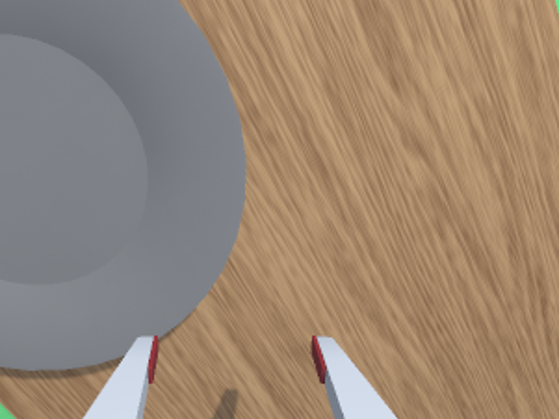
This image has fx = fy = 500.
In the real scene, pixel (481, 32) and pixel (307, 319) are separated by 13.4 cm, point to point.
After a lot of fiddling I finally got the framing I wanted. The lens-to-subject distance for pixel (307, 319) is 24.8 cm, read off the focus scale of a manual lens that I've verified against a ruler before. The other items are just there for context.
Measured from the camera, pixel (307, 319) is 24.8 cm away.
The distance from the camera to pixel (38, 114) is 19.4 cm.
